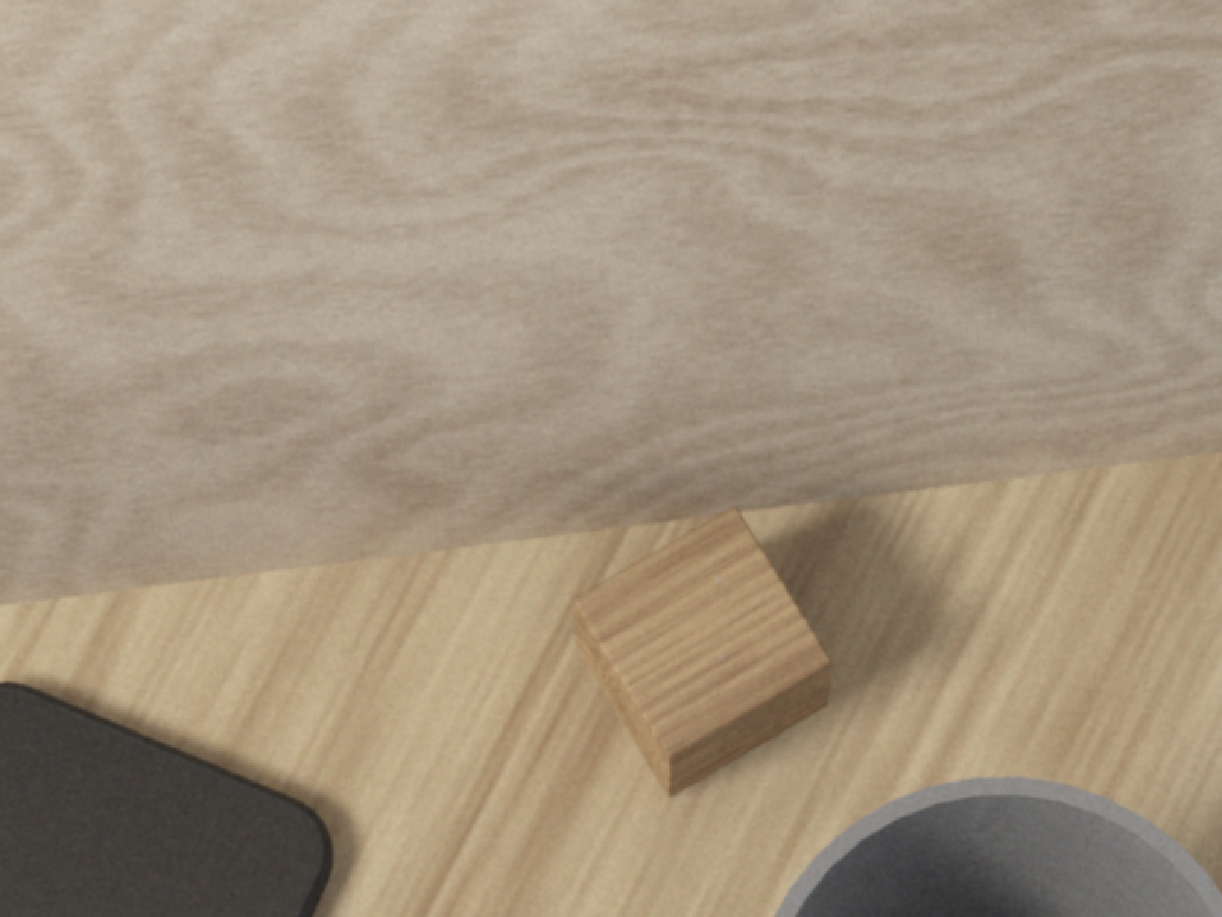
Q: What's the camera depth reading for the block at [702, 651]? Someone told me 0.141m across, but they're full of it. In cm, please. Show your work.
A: True size ~ 3.6 cm
Edge pixels: (613, 704), (791, 597)
Size in the image = sqrt((791 - 613)**2 + (704 - 597)**2) = 208 px
Focal length ~ 5420 px
Depth = focal length * true size / size in the image = 5420 * 3.6 / 208 = 93.8 cm
